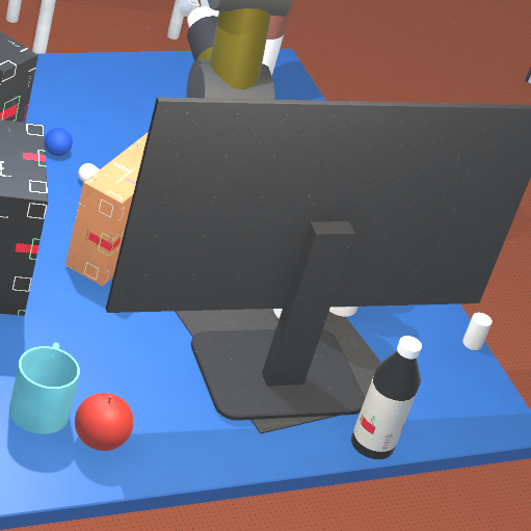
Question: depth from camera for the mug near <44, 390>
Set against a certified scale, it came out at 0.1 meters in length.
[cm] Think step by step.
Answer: Actual size = 10.0 cm, as given
Endpoints: (35, 433), (54, 343)
Size in the image = sqrt((54 - 35)^2 + (433 - 343)^2) = 92 px
Focal length ≈ 1890 px
Distance = focal length * actual size / size in the image = 1890 * 10.0 / 92 = 205.4 cm
